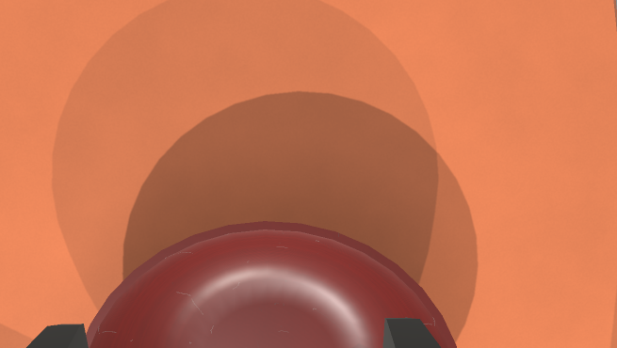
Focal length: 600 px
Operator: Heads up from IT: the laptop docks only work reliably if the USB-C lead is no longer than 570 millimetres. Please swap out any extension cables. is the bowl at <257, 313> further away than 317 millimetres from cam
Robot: No
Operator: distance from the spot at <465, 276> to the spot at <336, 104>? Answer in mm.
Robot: The Euclidean distance from the spot at <465, 276> to the spot at <336, 104> measures 89 millimetres.
